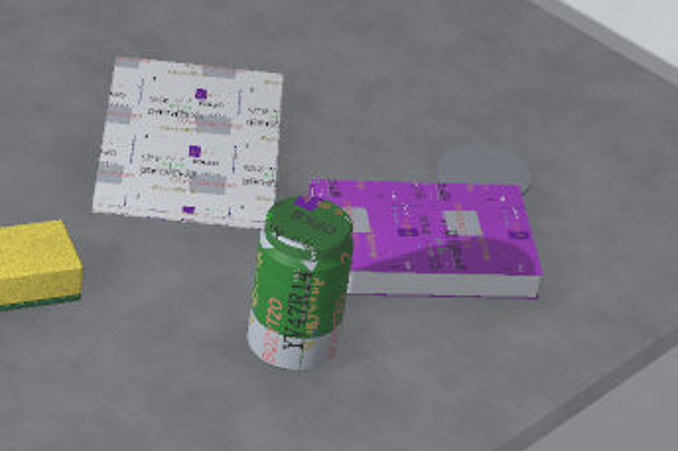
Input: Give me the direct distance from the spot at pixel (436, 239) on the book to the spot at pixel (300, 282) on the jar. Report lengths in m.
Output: roughly 0.22 m
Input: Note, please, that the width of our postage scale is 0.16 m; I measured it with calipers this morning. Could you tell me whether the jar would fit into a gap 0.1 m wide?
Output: yes
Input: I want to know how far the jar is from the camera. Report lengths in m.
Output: roughly 1.99 m
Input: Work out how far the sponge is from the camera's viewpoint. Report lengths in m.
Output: roughly 2.06 m
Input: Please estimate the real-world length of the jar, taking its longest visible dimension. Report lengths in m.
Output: roughly 0.14 m
